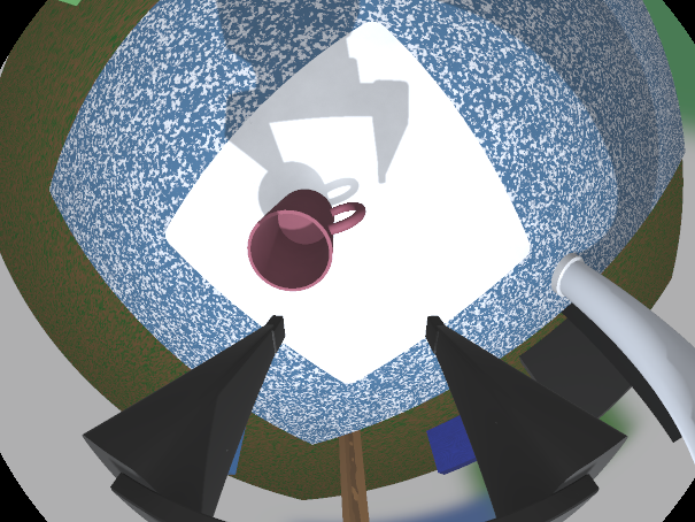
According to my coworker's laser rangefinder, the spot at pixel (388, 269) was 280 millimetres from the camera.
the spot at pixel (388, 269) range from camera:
280 millimetres
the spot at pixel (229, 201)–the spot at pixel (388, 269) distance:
190 millimetres
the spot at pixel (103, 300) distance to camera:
1131 millimetres
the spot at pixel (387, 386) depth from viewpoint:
371 millimetres
